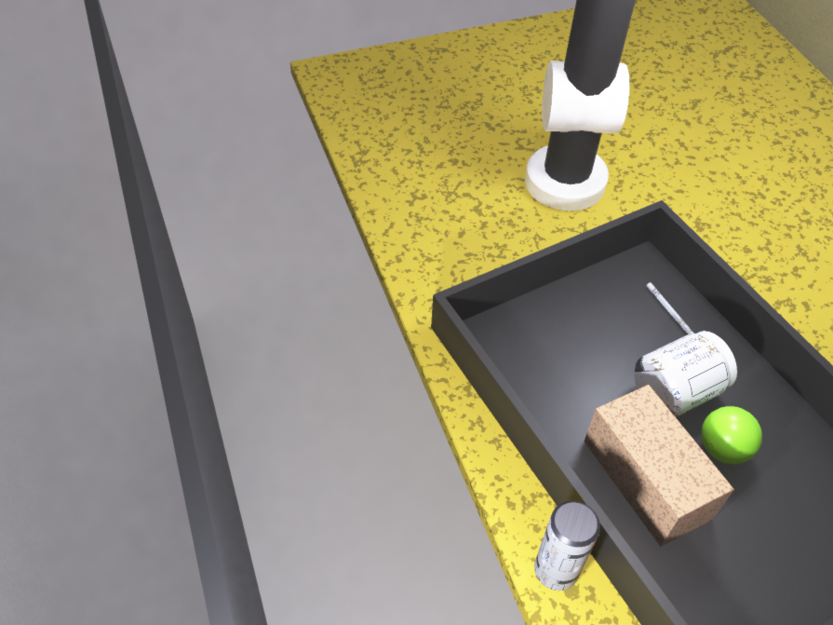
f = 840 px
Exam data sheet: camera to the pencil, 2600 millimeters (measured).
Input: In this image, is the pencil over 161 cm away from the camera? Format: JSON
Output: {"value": true}
